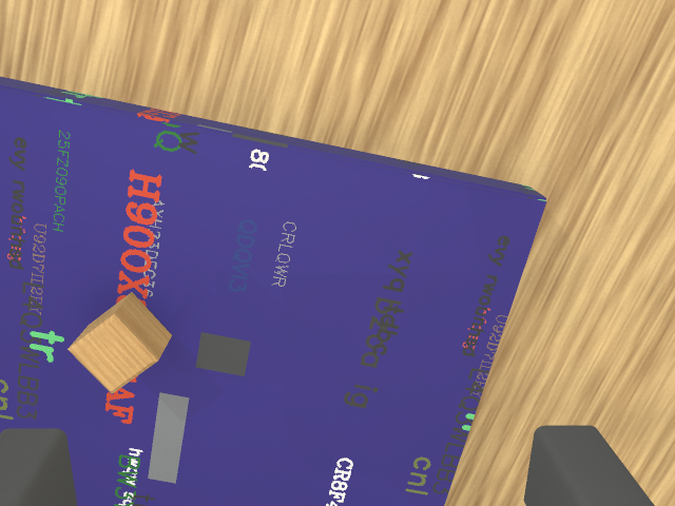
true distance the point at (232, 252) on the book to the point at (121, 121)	5.4 cm
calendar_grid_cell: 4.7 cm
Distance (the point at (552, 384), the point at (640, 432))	4.4 cm
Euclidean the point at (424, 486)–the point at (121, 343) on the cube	12.6 cm
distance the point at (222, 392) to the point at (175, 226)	6.4 cm
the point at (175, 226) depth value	19.7 cm
